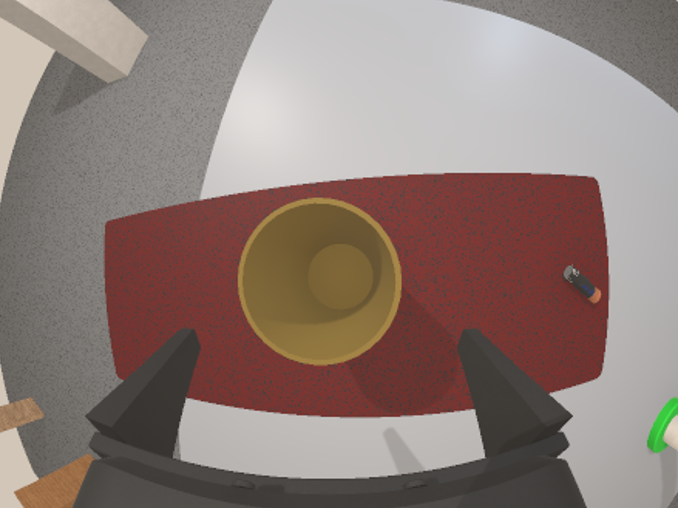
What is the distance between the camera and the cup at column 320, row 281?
0.236m.

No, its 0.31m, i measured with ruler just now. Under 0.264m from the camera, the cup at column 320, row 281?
No.

